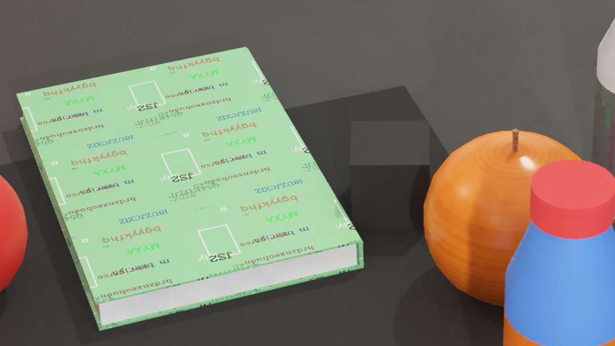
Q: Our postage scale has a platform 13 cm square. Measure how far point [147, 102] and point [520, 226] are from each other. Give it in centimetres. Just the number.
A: 24.2
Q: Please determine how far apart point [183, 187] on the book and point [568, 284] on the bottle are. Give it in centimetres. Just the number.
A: 26.7
